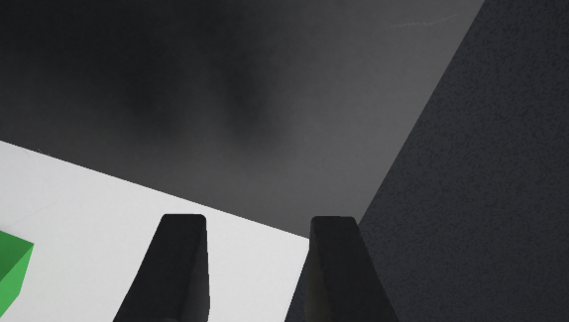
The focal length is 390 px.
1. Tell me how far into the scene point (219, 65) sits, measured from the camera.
12.2 cm
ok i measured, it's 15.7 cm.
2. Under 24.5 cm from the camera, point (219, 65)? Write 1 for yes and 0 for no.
1
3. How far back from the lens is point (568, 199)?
132.8 cm
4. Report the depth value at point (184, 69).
15.7 cm
